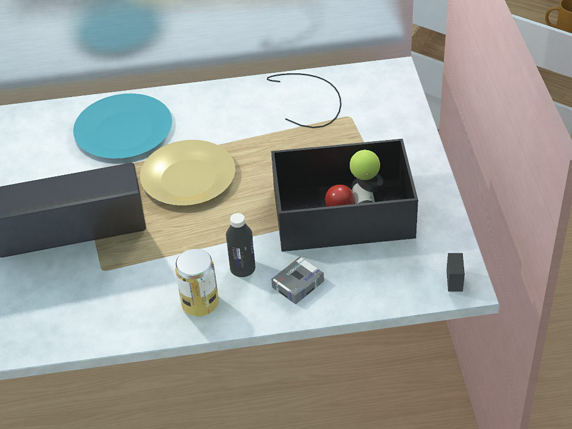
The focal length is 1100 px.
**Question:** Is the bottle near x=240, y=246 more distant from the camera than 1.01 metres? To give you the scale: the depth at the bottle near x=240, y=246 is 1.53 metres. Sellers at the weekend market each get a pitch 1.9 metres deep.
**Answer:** Yes

